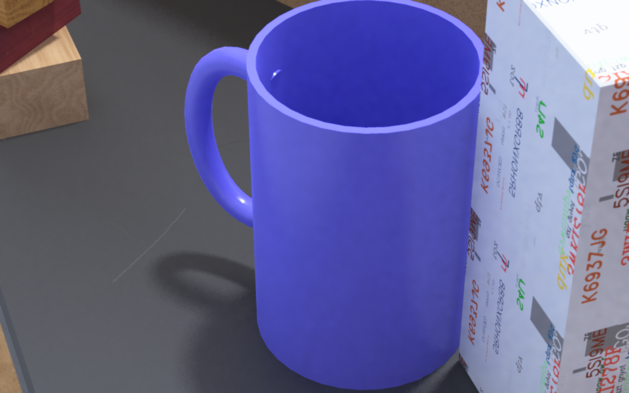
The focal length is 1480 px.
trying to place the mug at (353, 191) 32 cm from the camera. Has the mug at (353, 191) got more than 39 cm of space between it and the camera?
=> Yes.
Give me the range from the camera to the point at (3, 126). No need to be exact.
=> Depth: 63 cm.
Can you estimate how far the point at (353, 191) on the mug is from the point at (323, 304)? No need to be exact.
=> Just about 5 cm.
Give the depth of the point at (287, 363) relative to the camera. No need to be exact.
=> It's about 53 cm away.
